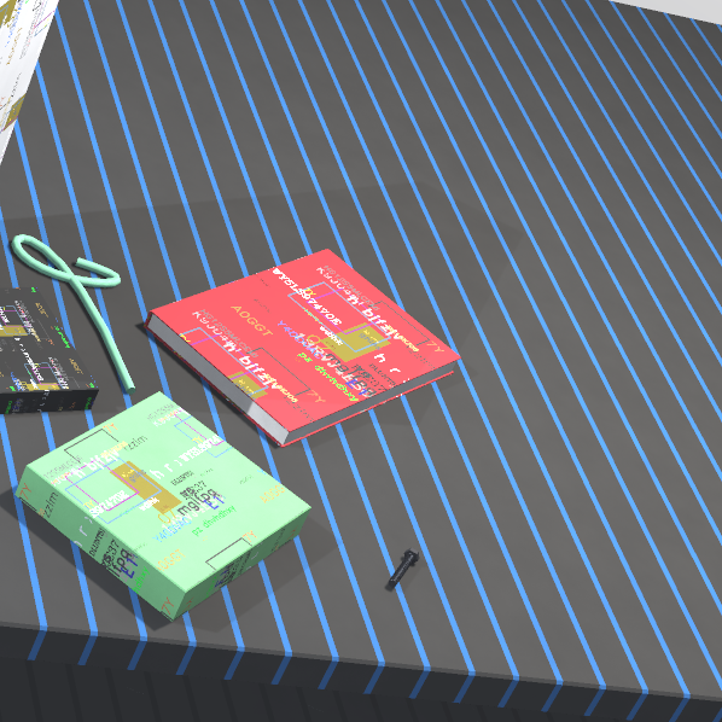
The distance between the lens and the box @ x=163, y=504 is 1.59 m.
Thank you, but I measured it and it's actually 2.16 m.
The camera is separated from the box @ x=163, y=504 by 2.16 m.
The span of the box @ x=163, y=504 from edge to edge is 0.19 m.
